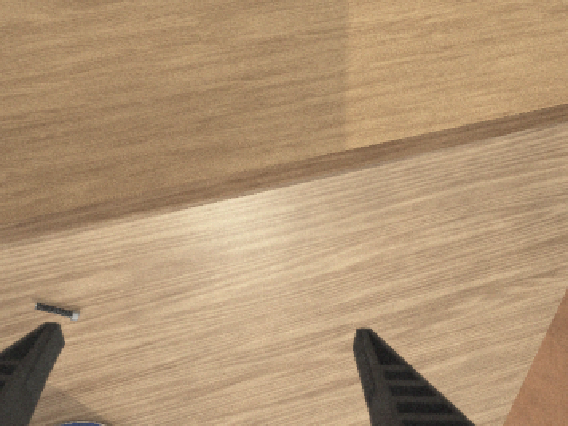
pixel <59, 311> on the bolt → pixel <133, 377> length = 9.7 cm
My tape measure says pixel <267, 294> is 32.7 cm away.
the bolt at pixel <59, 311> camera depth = 27.3 cm
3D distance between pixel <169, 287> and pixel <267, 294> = 7.6 cm
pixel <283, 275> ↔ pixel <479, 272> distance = 18.9 cm
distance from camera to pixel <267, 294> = 32.7 cm
